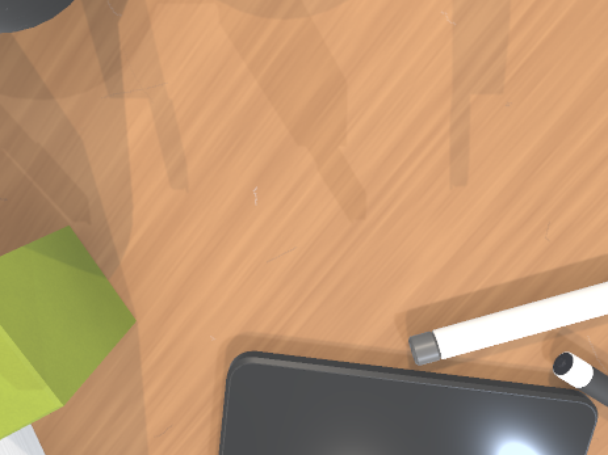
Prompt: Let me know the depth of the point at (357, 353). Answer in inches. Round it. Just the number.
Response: 7

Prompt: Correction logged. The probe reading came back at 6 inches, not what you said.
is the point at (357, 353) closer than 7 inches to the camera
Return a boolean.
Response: True

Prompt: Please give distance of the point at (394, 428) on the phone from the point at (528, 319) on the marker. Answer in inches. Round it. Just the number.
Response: 2

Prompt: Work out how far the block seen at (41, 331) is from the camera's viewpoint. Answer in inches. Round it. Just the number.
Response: 4

